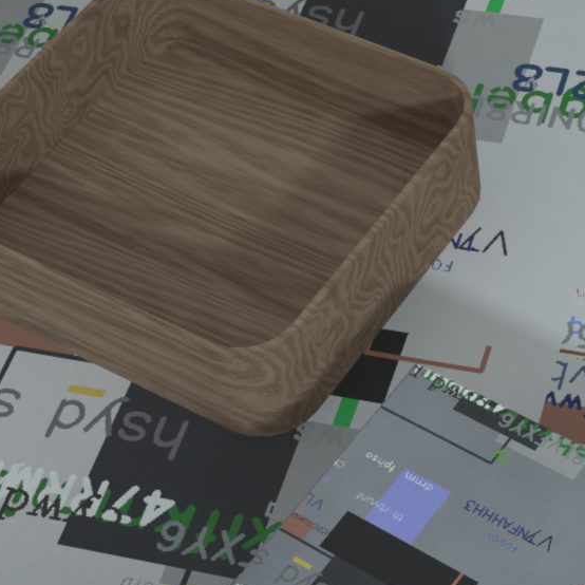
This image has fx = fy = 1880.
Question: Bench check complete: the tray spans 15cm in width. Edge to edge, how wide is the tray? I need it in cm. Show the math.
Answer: Real size = 15.0 cm (as stated)
Answer: 15.0 cm
